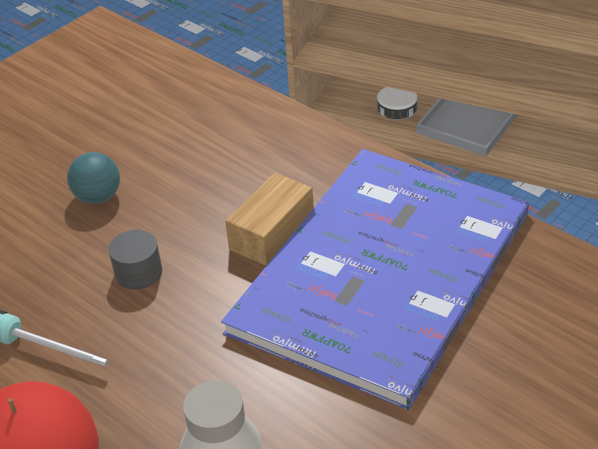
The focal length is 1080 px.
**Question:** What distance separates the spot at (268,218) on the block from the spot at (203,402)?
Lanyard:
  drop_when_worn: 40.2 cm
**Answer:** ~25.1 cm

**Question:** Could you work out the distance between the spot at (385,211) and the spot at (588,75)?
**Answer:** ~137.4 cm

